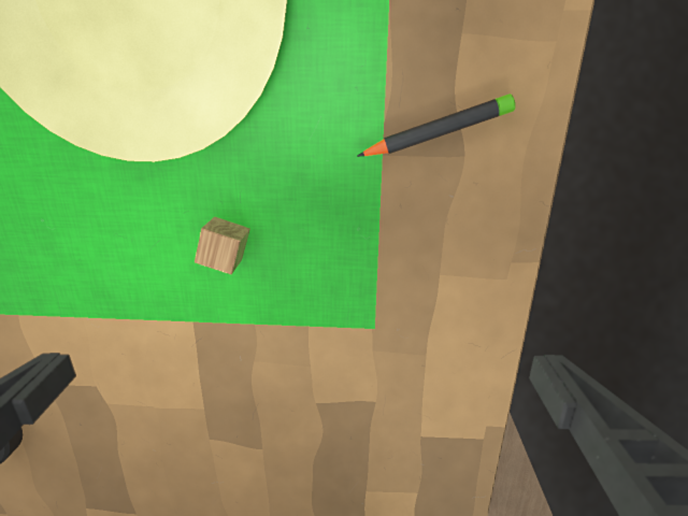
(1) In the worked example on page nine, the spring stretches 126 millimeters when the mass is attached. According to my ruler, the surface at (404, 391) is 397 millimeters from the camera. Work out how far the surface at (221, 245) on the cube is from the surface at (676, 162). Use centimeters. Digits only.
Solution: 50.2
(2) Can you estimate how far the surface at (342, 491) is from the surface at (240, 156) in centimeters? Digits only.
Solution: 36.8
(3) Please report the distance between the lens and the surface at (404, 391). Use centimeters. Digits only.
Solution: 39.7
